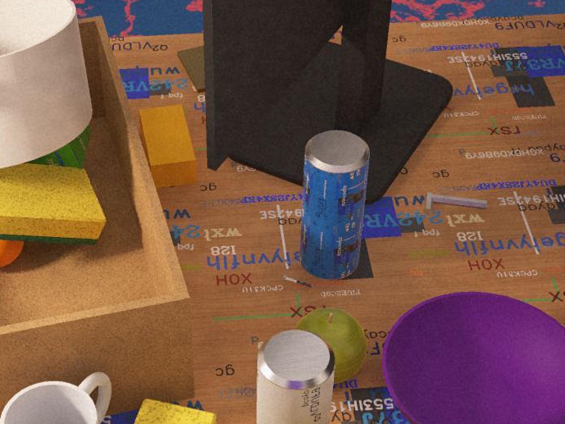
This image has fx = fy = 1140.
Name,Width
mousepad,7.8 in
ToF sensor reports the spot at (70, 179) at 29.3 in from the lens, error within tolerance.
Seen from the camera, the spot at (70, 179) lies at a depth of 29.3 in.
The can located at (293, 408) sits 22.6 in from the camera.
